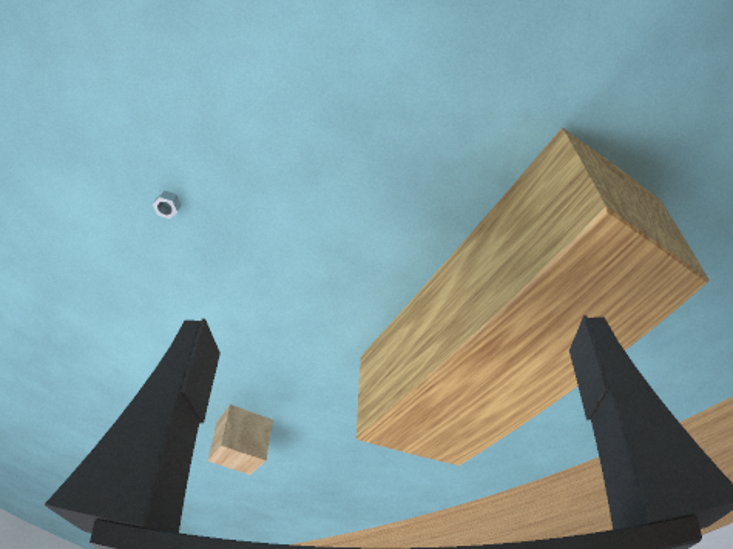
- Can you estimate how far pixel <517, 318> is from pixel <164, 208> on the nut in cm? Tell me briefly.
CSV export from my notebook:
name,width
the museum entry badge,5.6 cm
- 14.3 cm
